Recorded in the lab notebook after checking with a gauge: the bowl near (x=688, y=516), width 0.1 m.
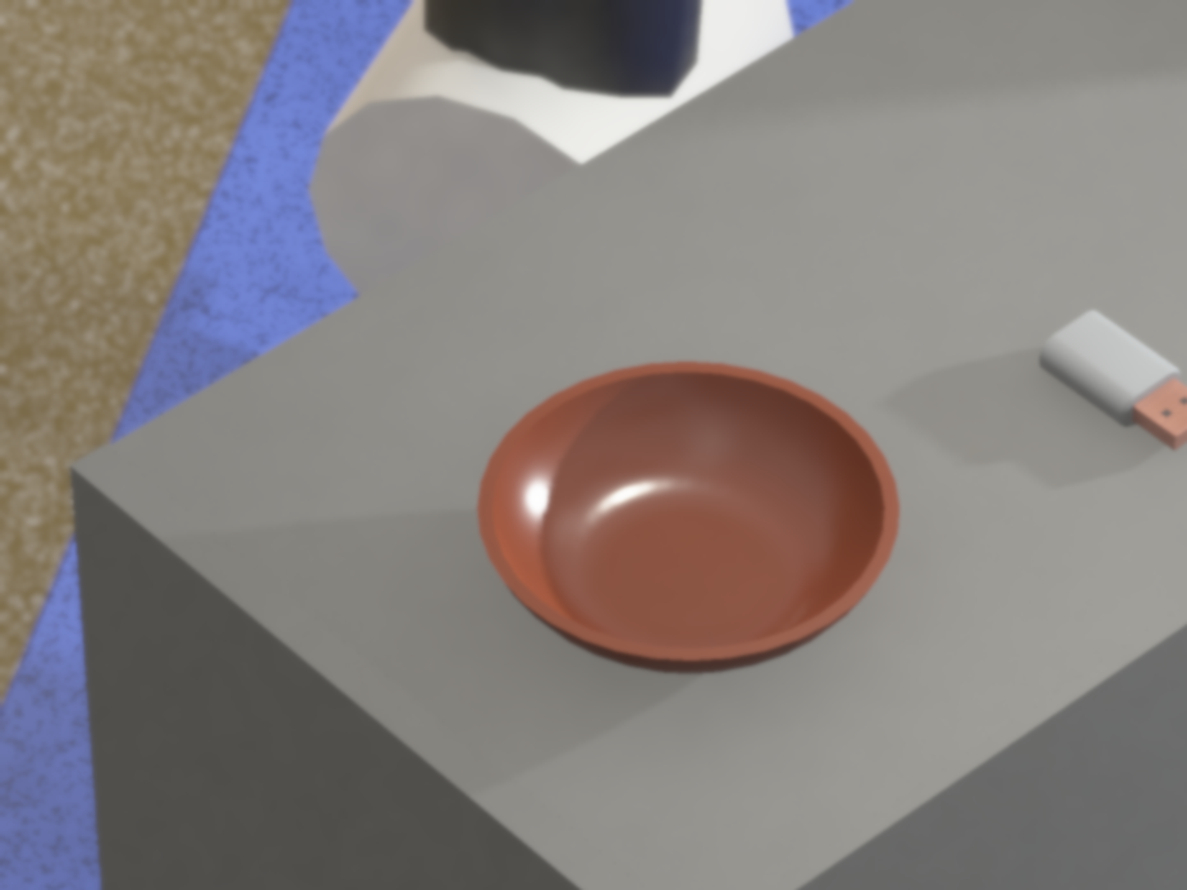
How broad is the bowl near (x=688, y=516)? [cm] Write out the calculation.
Physical span = 10.0 cm, as given
There's nothing to calculate: the width is 10.0 cm.
